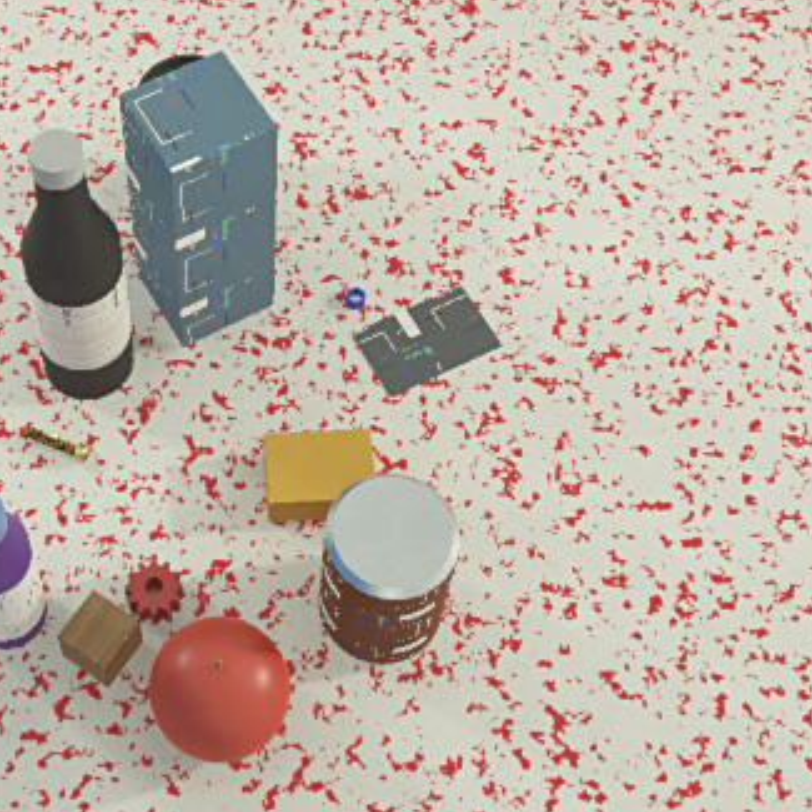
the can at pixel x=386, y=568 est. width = 0.068 m
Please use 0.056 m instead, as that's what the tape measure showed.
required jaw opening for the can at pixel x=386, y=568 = 0.056 m
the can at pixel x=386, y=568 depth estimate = 0.724 m
